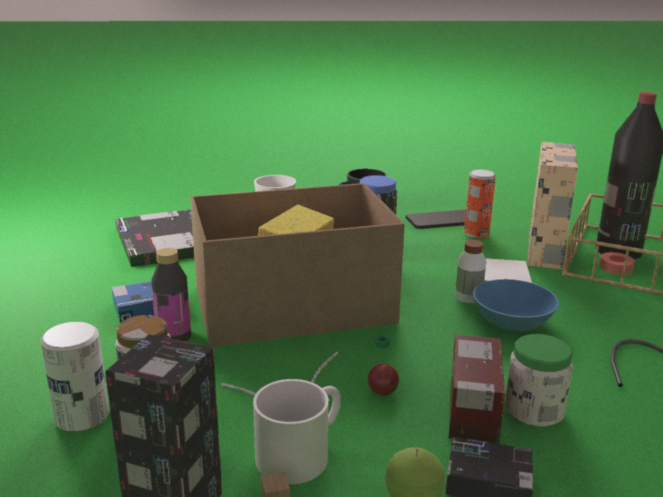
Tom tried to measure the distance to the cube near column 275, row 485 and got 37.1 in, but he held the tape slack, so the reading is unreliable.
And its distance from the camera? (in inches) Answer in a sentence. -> It's roughly 29.9 in from the lens.
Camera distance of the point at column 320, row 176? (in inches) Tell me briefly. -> Maybe 72.2 in.
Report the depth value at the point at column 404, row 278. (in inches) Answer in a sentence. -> The point at column 404, row 278 sits about 50.7 in away.
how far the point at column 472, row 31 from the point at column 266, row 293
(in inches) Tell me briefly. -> About 166.3 in, straight-line.
